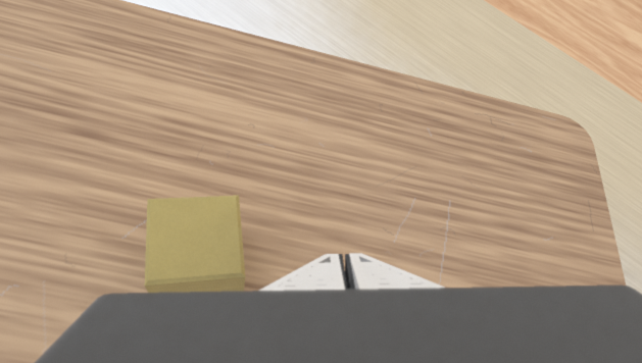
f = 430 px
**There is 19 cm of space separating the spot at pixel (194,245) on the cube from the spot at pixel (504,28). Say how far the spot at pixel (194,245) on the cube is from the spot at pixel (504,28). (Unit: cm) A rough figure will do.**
19 cm

